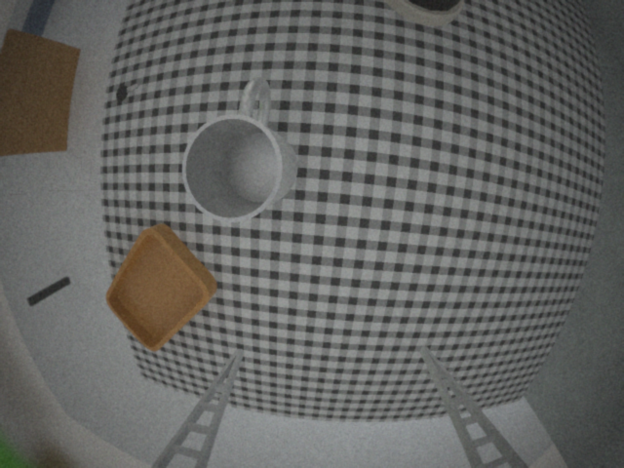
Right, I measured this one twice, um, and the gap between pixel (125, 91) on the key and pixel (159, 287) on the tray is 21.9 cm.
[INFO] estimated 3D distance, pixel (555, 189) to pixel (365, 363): 29.2 cm
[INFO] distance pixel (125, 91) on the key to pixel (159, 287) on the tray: 21.9 cm
